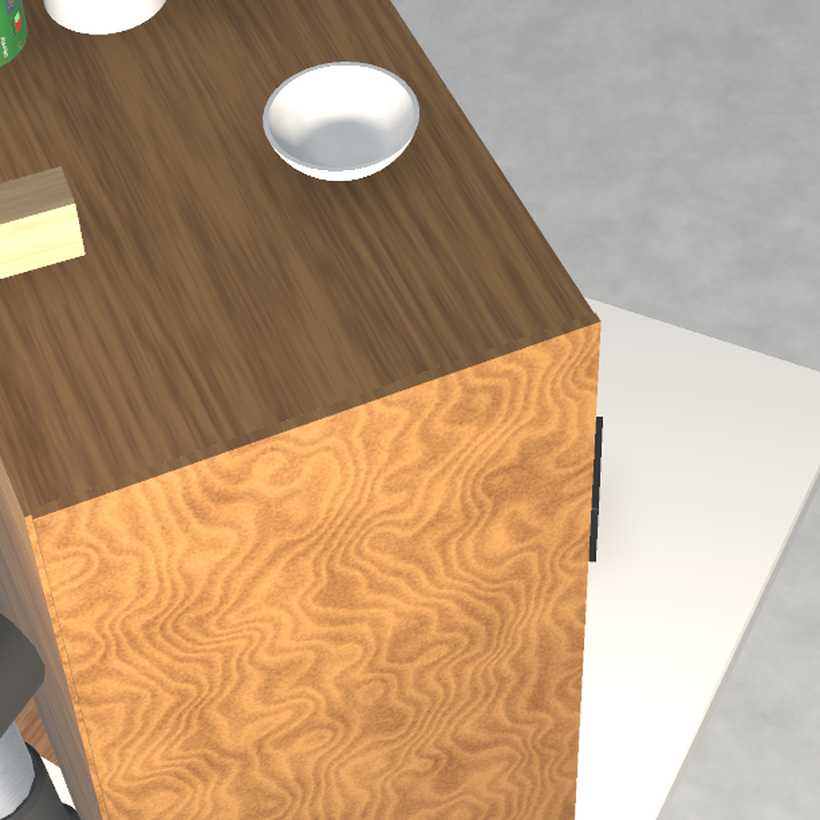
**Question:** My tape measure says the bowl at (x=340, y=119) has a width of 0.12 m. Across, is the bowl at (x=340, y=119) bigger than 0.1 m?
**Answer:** yes

